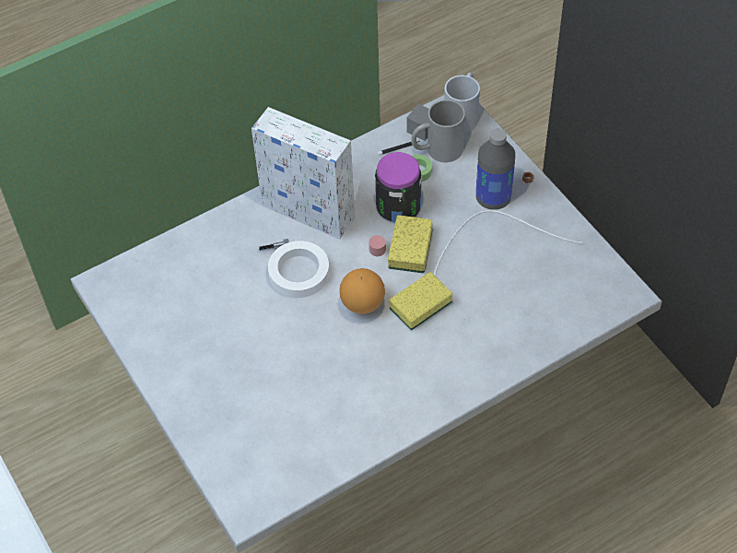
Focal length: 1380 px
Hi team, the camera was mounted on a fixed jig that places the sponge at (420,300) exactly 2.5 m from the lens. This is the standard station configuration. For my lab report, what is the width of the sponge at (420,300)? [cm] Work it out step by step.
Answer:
Distance ~ 250.0 cm, as given
Edges: (410, 285), (432, 316)
Span in pixels = sqrt((432 - 410)**2 + (316 - 285)**2) = 38 px
True span = distance * span in pixels / focal length = 250.0 * 38 / 1380 = 6.9 cm
